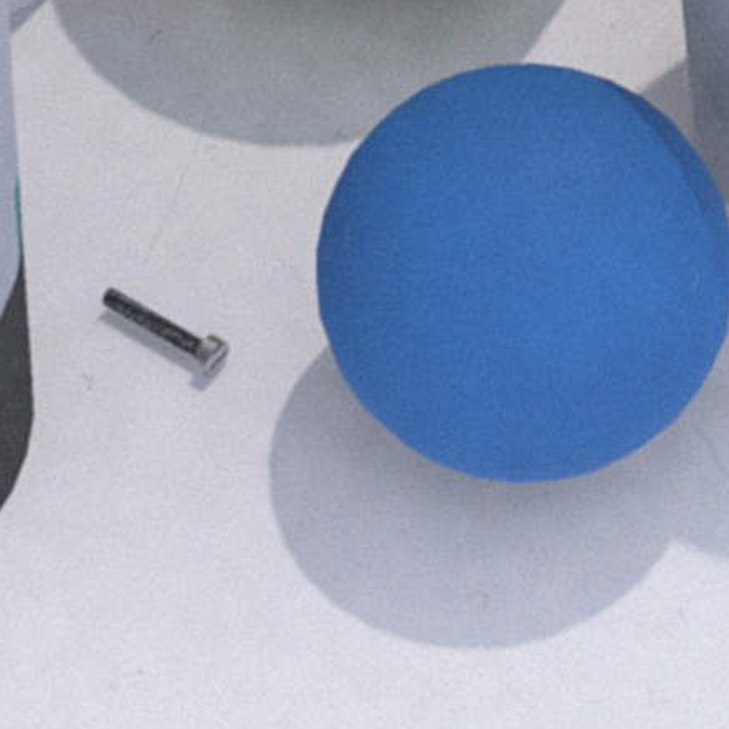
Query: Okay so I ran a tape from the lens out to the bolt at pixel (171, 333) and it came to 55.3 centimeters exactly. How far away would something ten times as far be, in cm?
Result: 553
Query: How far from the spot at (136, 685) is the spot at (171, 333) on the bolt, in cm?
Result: 4.7
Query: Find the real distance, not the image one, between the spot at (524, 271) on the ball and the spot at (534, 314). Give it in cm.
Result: 0.5
